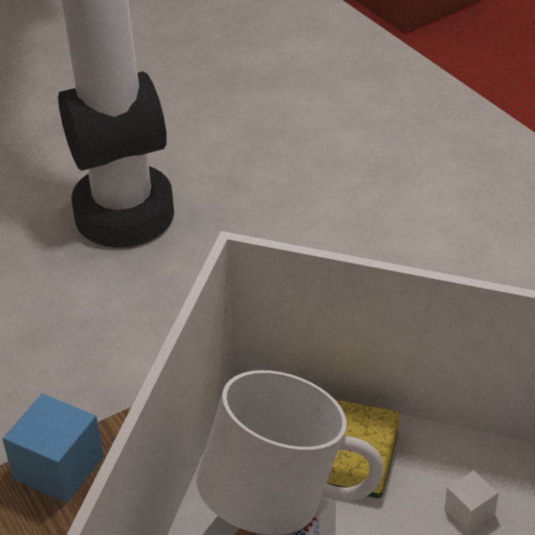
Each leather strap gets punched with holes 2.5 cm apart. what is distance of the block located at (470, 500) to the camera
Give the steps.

Actual size ≈ 3.8 cm
Opposite edges: (454, 517), (488, 484)
Apparent size = √((488 − 454)² + (517 − 484)²) = 47 px
Focal length ≈ 1280 px
Depth = focal length × actual size ÷ apparent size = 1280 × 3.8 ÷ 47 = 103.5 cm
